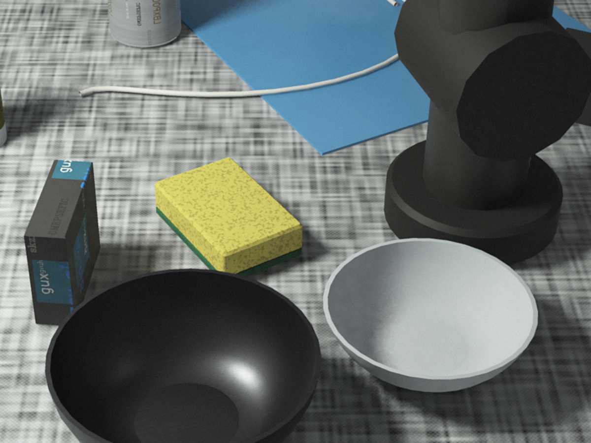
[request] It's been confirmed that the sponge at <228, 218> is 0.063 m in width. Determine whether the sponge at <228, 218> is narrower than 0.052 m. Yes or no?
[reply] no
